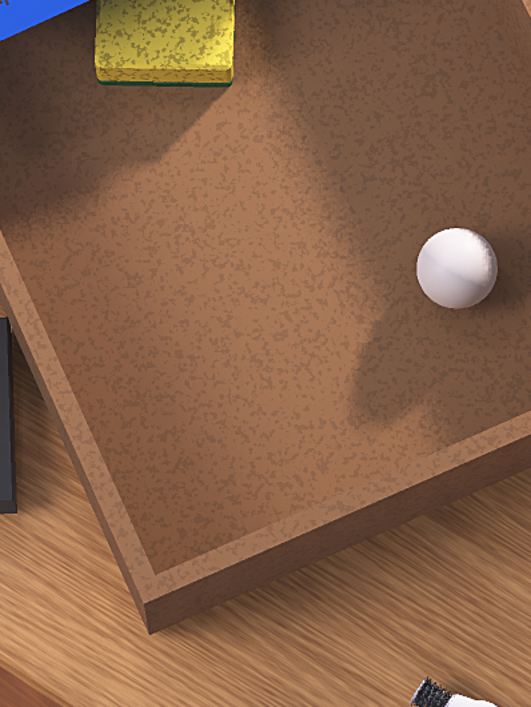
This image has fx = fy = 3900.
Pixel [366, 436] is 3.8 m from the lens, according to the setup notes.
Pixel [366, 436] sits 3.8 m from the camera.
